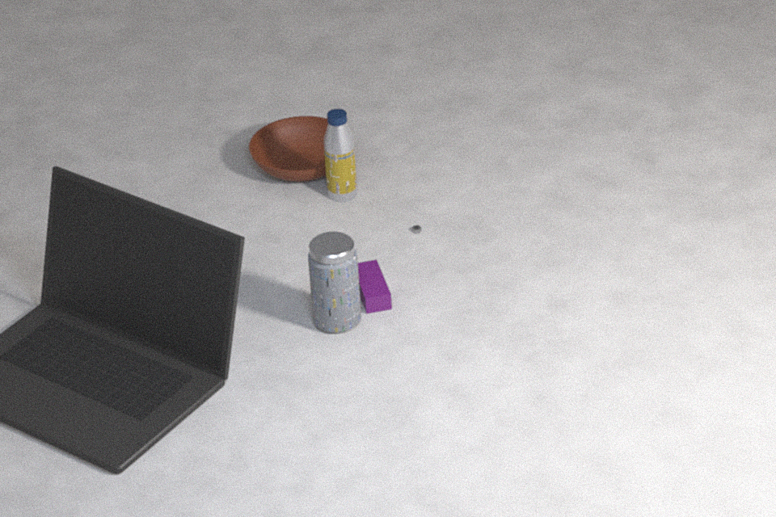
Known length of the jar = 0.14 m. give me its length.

0.14 m

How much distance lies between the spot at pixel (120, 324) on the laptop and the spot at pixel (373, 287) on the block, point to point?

0.35 m

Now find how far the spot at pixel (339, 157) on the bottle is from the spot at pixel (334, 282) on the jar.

0.33 m

